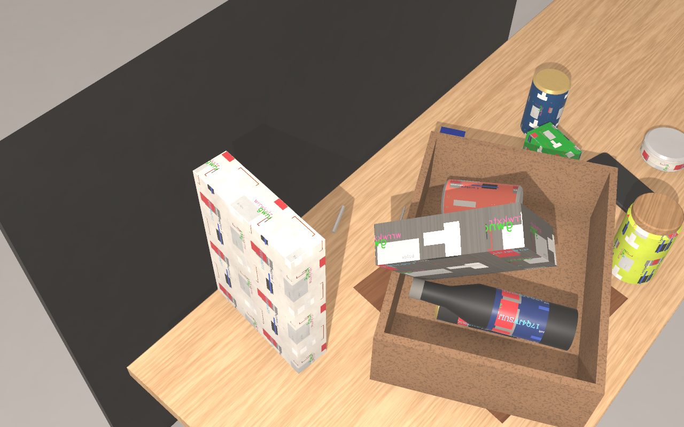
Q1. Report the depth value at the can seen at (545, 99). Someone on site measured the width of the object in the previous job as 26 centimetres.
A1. About 131.7 centimetres.

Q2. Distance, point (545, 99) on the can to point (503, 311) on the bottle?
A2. roughly 45.2 centimetres

